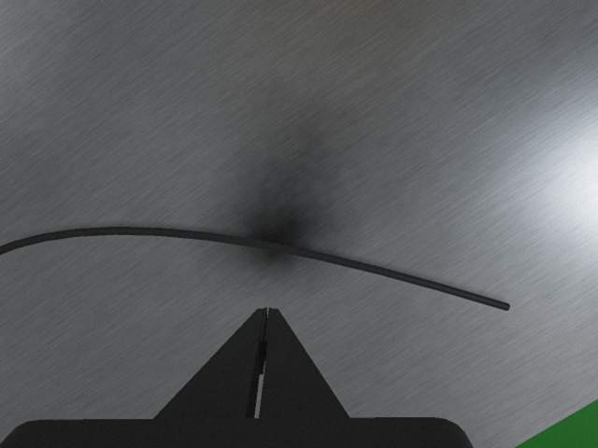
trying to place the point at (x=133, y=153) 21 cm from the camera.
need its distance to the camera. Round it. 20 cm
